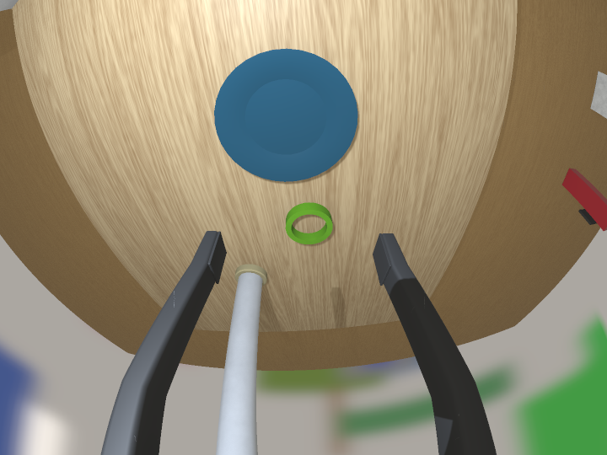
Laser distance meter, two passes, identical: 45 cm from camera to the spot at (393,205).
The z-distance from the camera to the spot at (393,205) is 45 cm.
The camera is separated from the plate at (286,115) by 32.9 cm.
